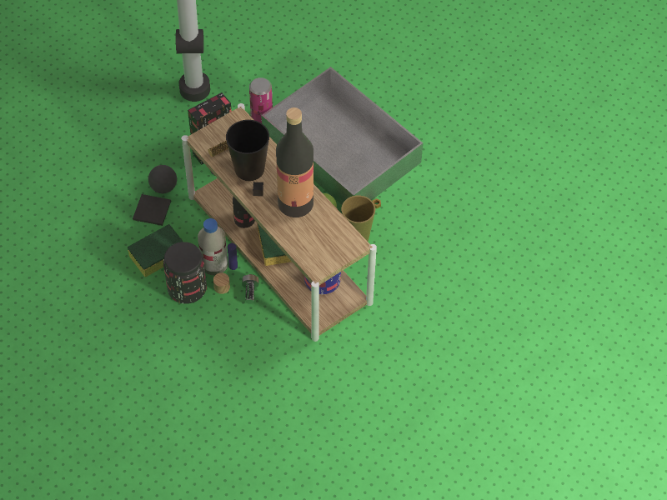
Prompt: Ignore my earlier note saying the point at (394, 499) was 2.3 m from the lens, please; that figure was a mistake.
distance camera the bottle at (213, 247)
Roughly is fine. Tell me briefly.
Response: Looks like 3.1 m.

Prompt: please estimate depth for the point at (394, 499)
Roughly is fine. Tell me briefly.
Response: Its depth is about 2.9 m.

